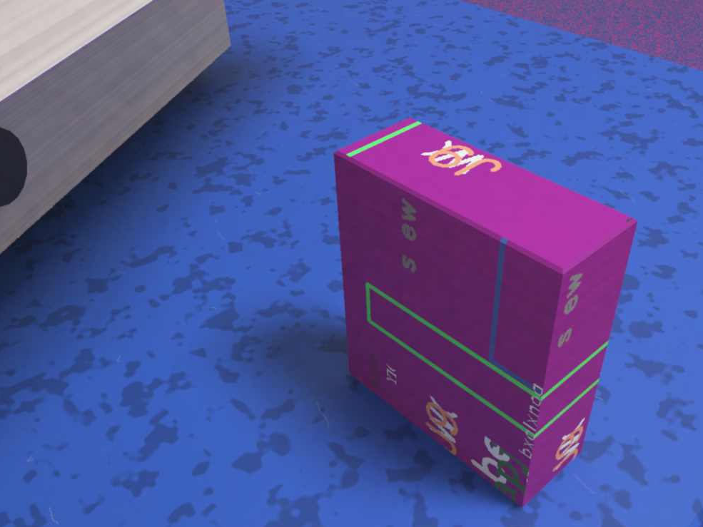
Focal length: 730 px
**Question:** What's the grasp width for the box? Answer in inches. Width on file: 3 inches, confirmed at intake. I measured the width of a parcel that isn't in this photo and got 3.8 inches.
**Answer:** 3

